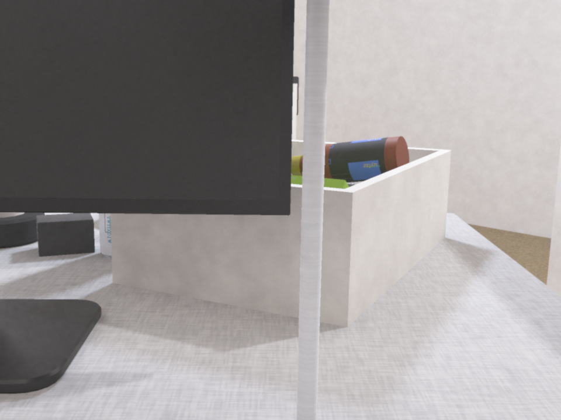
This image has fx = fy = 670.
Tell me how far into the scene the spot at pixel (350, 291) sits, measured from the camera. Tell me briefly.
The spot at pixel (350, 291) sits 587 millimeters from the camera.
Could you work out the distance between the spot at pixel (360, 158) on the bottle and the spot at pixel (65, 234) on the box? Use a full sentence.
Measured in 3D, the distance from the spot at pixel (360, 158) on the bottle to the spot at pixel (65, 234) on the box is 365 millimeters.
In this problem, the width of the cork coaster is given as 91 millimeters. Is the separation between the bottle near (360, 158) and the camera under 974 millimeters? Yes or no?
Yes
